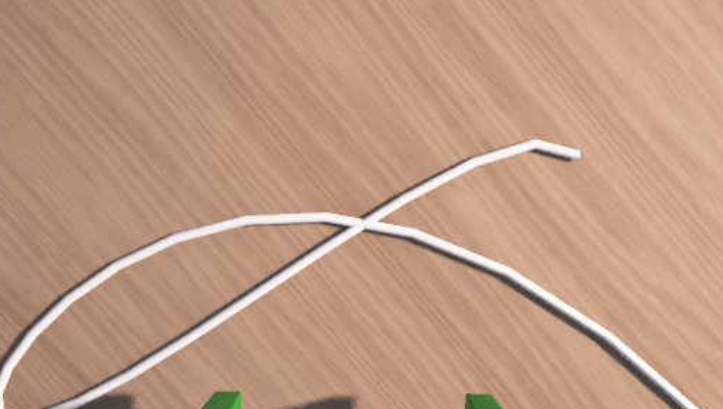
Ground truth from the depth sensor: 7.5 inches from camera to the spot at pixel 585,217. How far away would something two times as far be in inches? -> 15
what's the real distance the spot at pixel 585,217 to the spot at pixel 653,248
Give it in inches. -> 0.9
